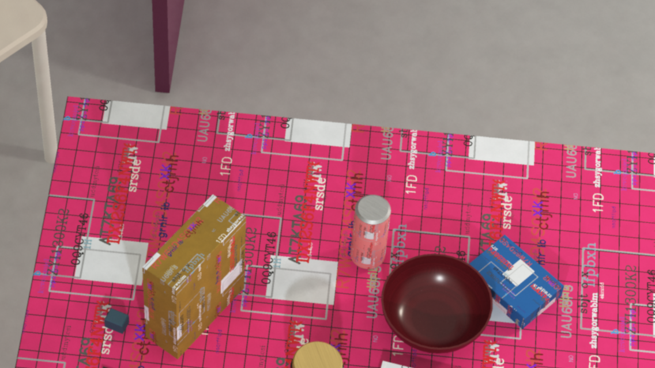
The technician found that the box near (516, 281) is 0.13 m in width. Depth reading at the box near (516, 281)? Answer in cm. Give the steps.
Real size ≈ 13.0 cm (as stated)
Edge pixels: (482, 253), (545, 309)
Apparent size = √((545 − 482)² + (309 − 253)²) = 84 px
Focal length ≈ 2140 px
Distance from the camera = focal length × real size ÷ apparent size = 2140 × 13.0 ÷ 84 = 331.2 cm
